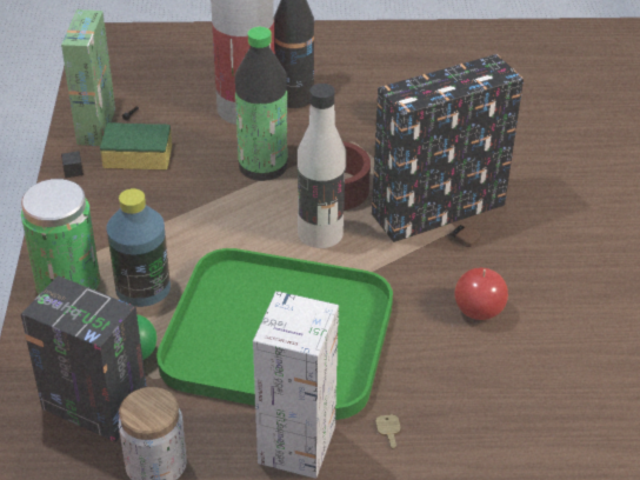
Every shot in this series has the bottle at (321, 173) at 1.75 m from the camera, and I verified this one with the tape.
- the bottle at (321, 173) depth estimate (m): 1.75
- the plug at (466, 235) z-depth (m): 1.86
